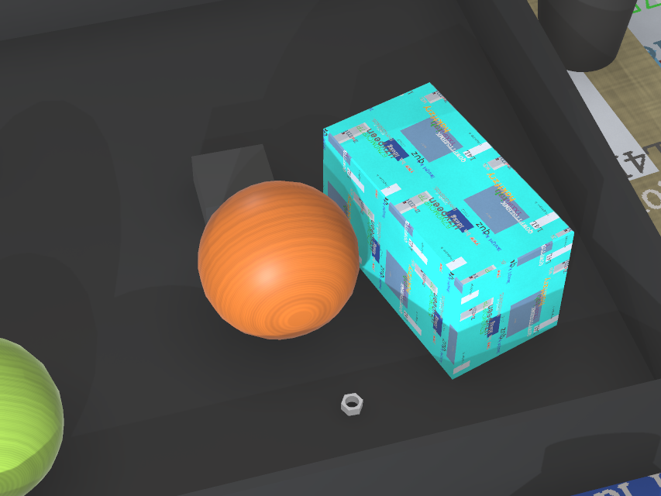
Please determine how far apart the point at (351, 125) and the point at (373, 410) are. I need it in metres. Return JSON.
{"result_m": 0.146}

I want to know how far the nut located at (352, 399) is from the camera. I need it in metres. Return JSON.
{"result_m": 0.784}

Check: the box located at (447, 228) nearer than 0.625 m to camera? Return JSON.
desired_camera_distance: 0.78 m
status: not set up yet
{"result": false}

